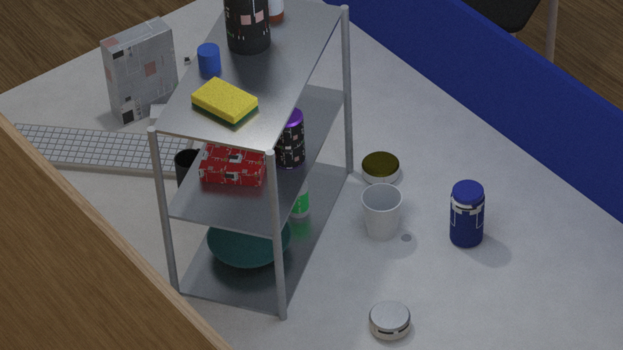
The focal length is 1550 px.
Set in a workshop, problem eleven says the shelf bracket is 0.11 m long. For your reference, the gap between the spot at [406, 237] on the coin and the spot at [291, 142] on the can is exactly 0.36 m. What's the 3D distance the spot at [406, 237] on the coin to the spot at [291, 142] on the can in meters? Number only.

0.36

